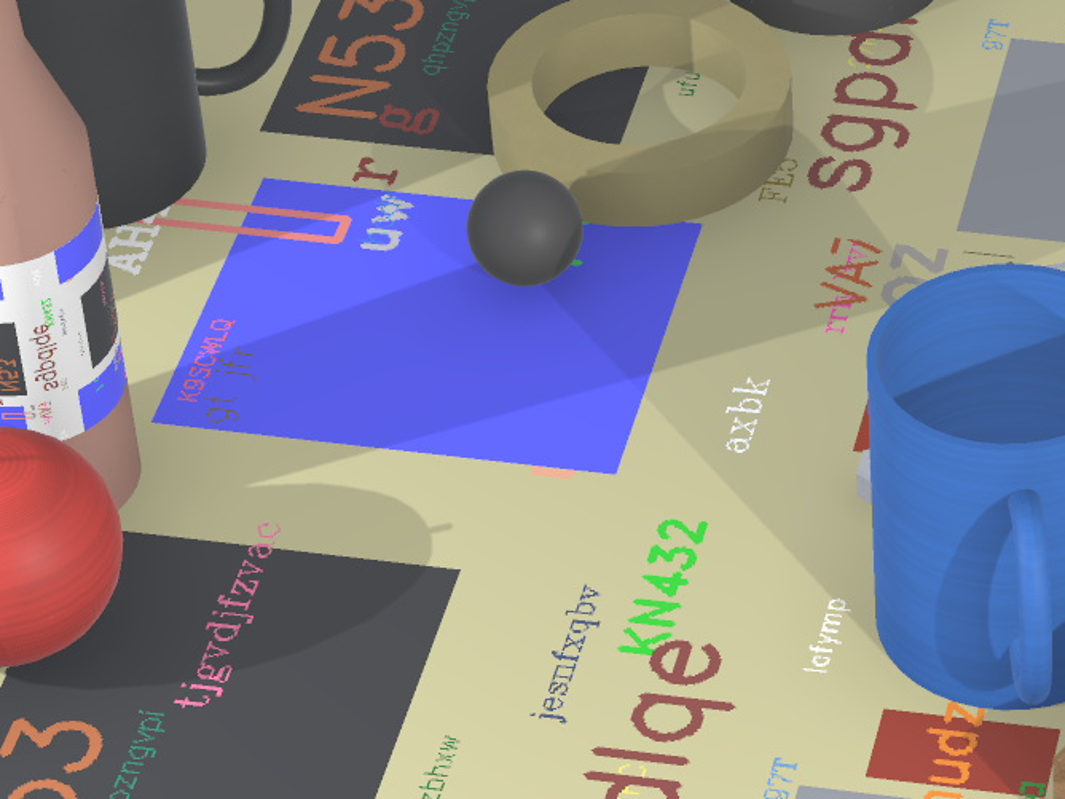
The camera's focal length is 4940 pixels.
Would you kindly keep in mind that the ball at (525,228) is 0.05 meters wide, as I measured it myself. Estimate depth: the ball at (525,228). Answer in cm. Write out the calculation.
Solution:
Real size ≈ 5.0 cm (from the question)
Endpoints: (467, 228), (582, 228)
Size in pixels = 582 − 467 = 115 px
Depth = focal length × real size / size in pixels = 4940 × 5.0 / 115 = 214.8 cm
